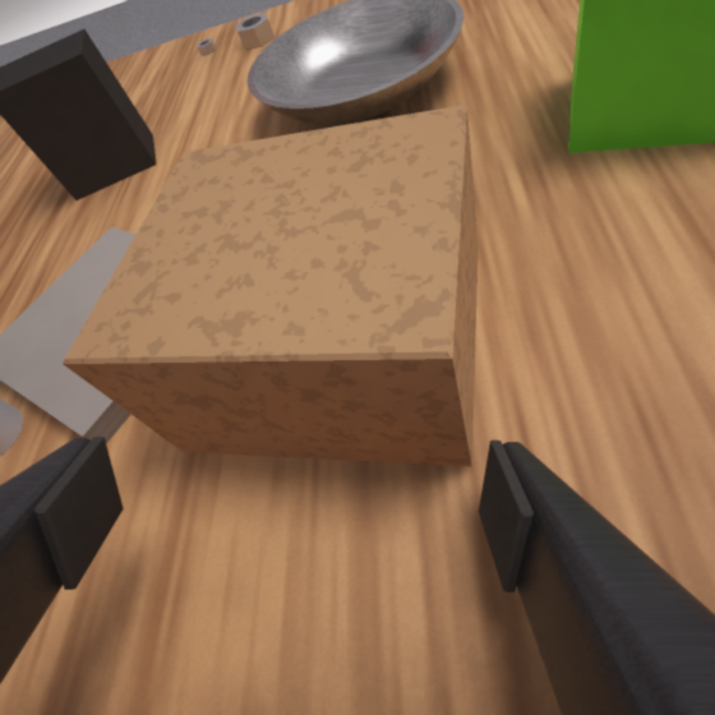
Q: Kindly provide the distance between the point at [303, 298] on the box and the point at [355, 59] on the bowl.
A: Looks like 19.5 centimetres.
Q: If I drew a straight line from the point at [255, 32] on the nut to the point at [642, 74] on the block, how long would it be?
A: 22.4 centimetres
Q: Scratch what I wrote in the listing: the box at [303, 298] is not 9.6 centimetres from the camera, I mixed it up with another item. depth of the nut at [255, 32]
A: I'd say 27.6 centimetres.
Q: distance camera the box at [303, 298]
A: Depth: 8.9 centimetres.
